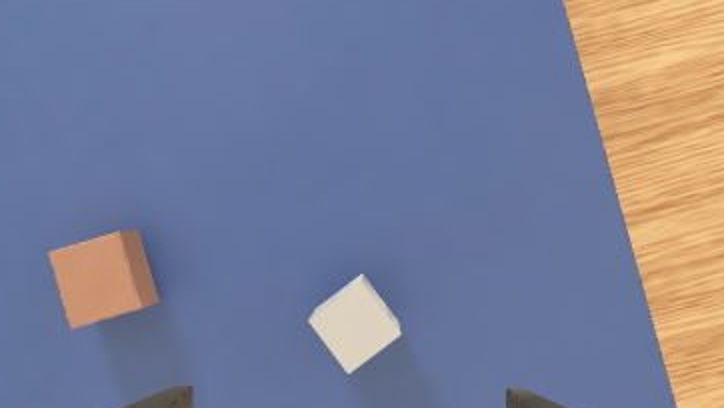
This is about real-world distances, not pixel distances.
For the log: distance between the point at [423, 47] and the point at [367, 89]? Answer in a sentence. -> It comes to 42 mm.
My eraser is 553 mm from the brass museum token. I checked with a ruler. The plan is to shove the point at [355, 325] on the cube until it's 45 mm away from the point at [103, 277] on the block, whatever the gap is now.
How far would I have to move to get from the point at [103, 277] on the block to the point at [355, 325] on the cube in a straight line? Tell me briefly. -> Just about 143 mm.
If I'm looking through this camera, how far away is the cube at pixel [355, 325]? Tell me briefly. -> Somewhere near 273 mm.
